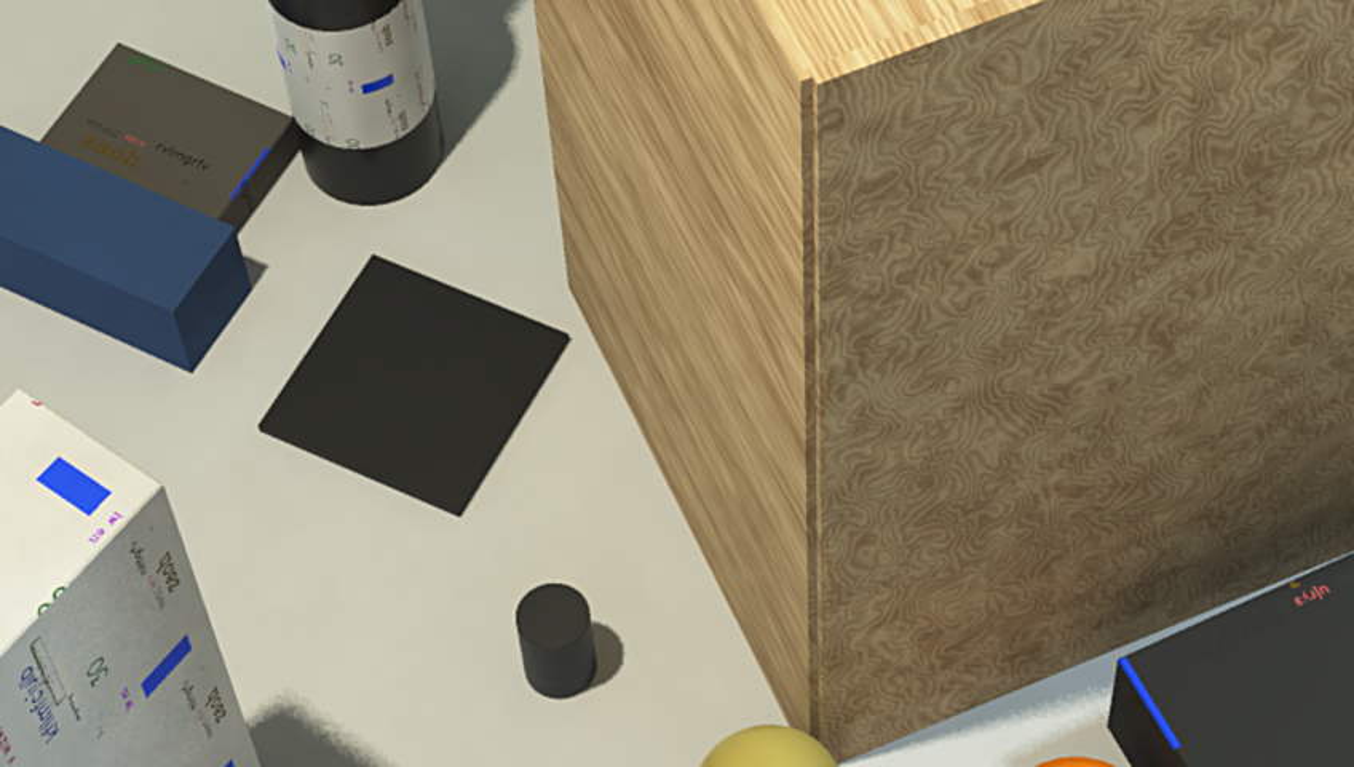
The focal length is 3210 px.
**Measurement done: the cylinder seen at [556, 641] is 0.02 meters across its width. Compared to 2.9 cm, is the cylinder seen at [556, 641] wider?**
no

